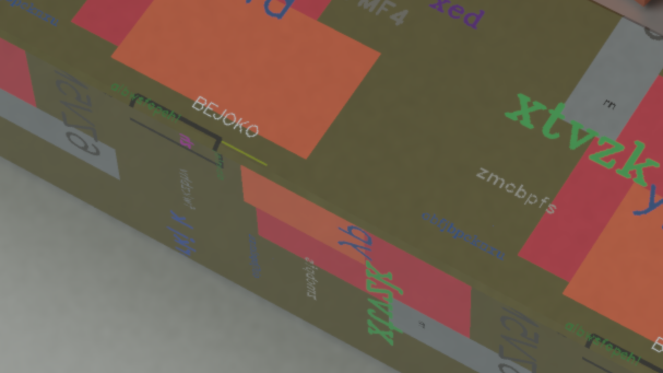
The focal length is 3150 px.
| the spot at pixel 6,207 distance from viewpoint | 449 millimeters |
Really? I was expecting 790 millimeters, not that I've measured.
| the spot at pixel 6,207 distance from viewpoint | 449 millimeters |
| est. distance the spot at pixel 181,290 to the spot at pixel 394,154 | 48 millimeters |
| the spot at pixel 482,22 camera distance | 418 millimeters |
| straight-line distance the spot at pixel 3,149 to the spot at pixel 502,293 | 87 millimeters |
